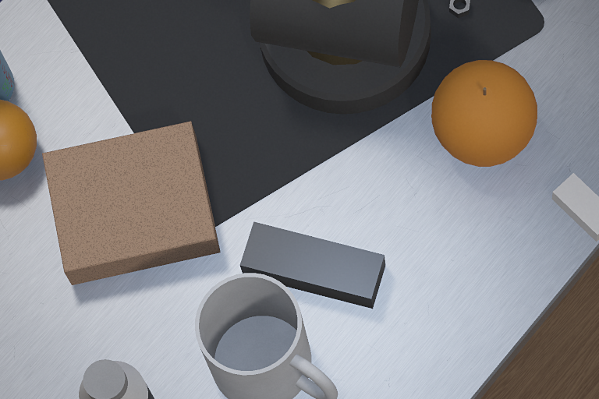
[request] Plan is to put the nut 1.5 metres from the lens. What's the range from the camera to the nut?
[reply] It's about 1.69 metres away.
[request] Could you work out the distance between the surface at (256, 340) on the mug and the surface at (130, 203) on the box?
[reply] Straight line: 0.14 metres.
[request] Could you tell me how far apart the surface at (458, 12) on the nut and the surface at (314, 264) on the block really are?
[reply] My estimate is 0.25 metres.
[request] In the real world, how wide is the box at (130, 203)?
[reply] Roughly 0.12 metres.
